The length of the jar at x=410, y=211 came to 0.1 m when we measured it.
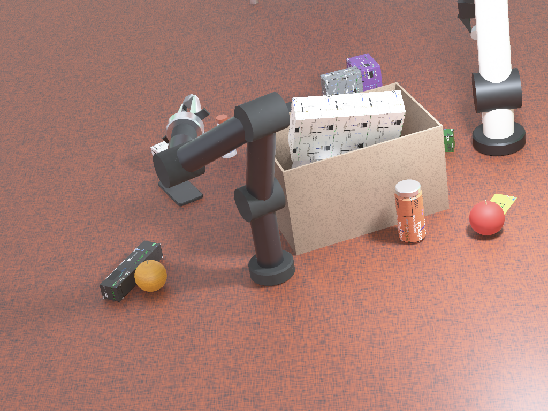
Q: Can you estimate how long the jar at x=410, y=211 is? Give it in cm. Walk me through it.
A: True span = 10.0 cm (as stated)
So the length is 10.0 cm.
